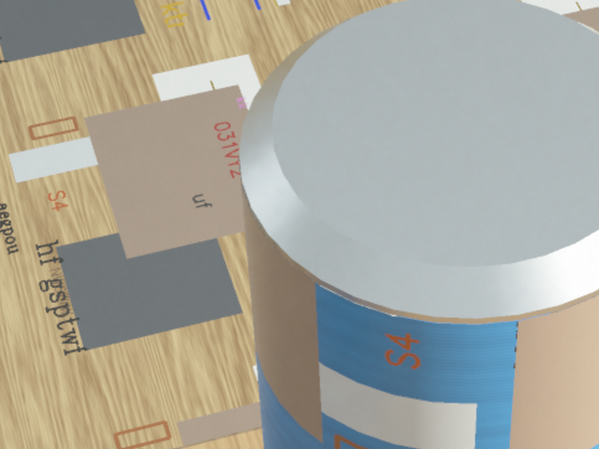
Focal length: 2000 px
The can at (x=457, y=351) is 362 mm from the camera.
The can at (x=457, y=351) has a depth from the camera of 362 mm.
